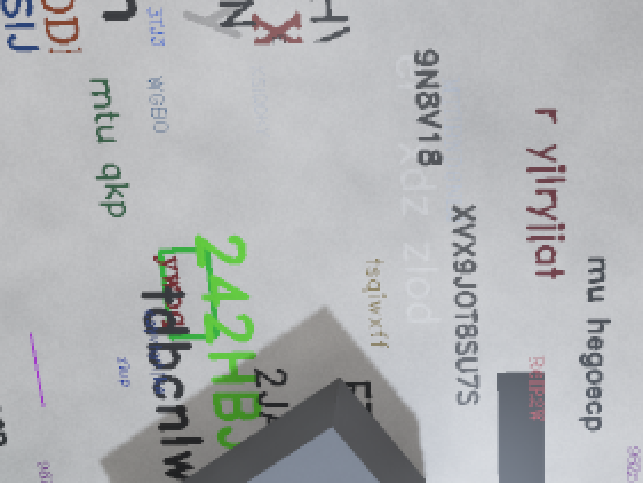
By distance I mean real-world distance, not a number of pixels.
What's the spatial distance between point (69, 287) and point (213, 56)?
0.07 m.
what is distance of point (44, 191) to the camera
0.33 m.
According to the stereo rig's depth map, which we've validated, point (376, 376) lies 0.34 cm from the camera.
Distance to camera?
That 0.34 cm doesn't fit this picture. I'd estimate 0.34 m.
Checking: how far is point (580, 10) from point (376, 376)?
0.11 m.
